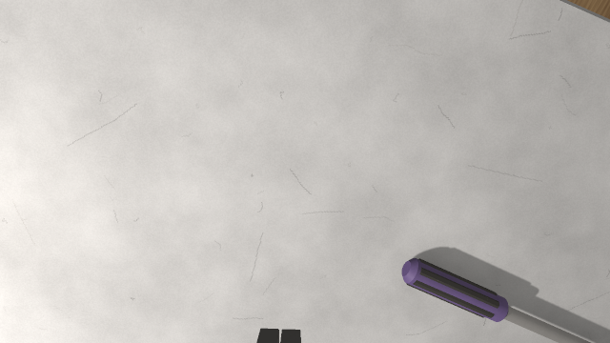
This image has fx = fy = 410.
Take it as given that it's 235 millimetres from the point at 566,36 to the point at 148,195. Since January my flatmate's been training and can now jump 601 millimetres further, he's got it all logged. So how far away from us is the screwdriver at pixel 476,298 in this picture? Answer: 235 millimetres
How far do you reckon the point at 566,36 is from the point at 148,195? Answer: 235 millimetres
